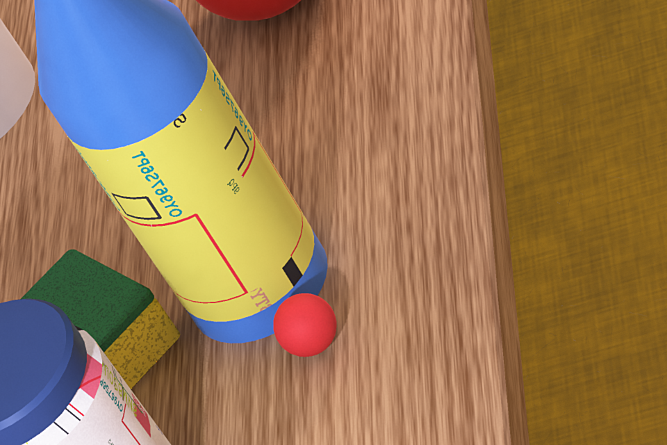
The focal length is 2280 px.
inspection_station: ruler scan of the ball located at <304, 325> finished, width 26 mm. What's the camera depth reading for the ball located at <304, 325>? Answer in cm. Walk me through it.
Real size: about 2.6 cm, as given
Edges: (273, 325), (336, 325)
Apparent size = 336 - 273 = 63 px
Depth = focal length * real size / apparent size = 2280 * 2.6 / 63 = 94.1 cm
